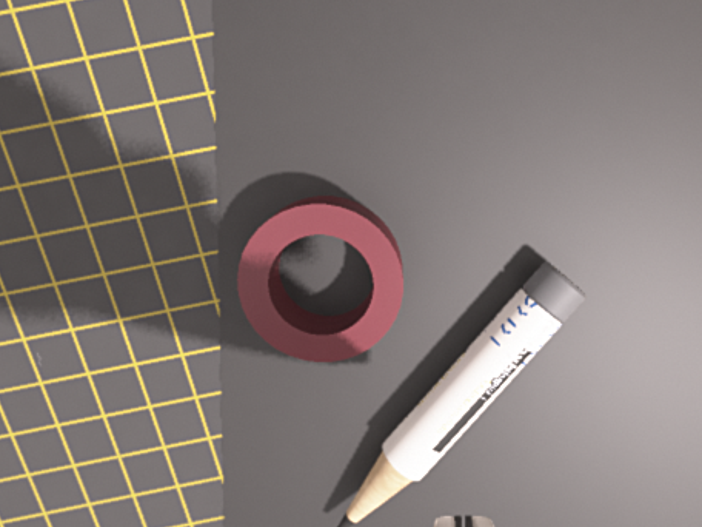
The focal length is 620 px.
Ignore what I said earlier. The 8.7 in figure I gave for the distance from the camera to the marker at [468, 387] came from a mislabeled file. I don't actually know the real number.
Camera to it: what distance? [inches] 7.8
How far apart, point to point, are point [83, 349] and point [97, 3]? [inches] 4.3
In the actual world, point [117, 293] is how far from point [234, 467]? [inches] 2.9
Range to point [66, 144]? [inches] 8.2
